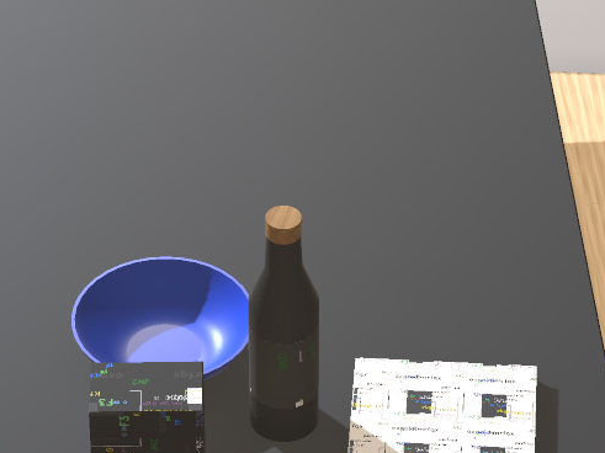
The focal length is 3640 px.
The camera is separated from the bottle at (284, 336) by 3.06 m.
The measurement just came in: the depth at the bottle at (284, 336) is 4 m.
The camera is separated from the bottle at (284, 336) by 4 m.
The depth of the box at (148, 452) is 3.89 m.
